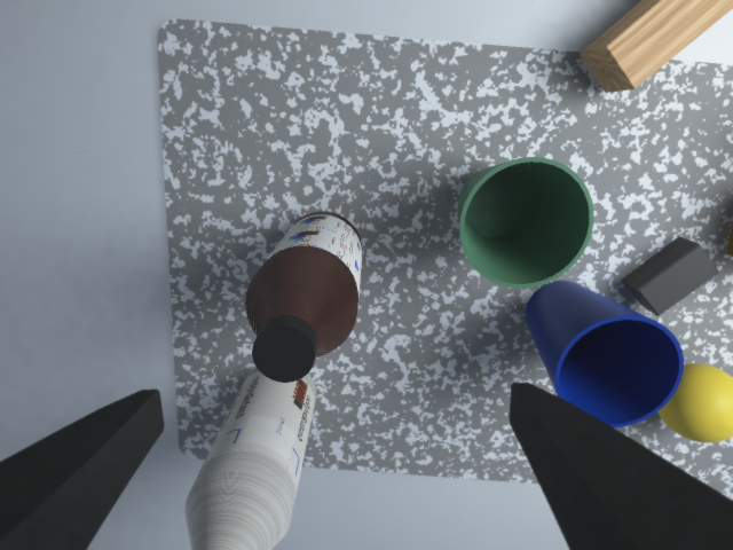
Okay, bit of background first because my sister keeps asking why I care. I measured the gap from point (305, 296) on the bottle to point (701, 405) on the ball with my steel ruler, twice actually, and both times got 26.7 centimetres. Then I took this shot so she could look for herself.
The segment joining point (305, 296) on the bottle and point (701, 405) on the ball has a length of 26.7 centimetres.
